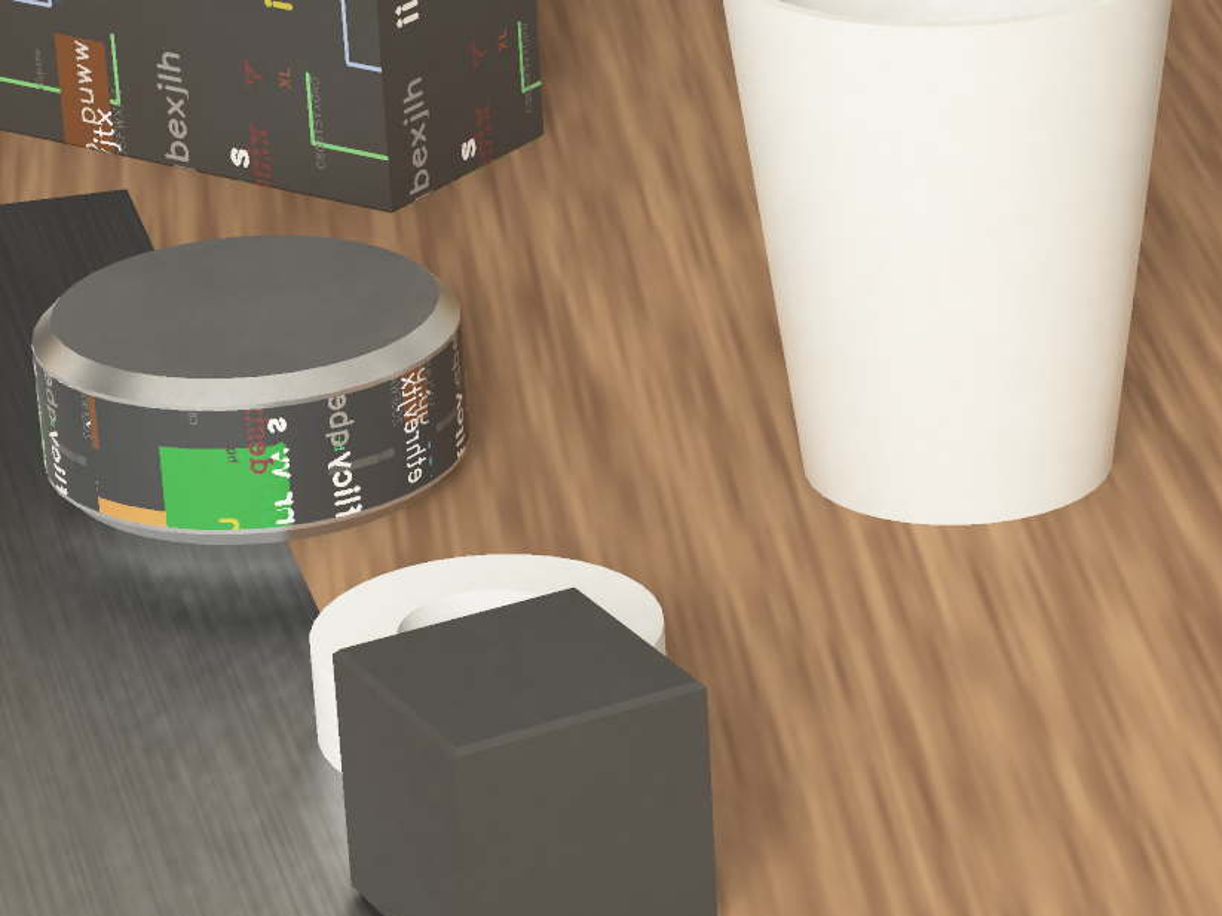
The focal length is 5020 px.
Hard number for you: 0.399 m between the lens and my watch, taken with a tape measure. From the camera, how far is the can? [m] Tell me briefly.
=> About 0.962 m from the camera.
